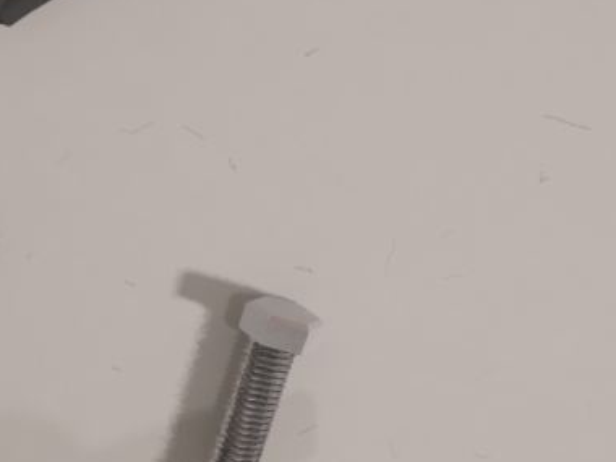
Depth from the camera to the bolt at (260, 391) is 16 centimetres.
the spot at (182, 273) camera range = 16 centimetres
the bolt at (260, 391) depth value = 16 centimetres
